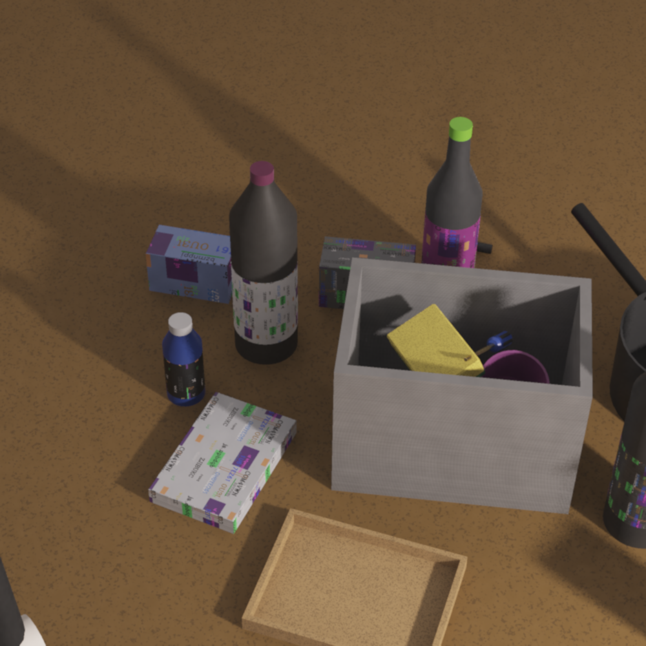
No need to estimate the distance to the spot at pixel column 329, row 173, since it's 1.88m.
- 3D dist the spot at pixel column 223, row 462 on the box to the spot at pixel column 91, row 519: 0.15m
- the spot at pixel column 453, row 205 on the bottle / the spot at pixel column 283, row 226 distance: 0.2m
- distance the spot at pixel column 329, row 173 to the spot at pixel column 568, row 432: 0.6m
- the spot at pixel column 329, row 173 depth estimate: 1.88m
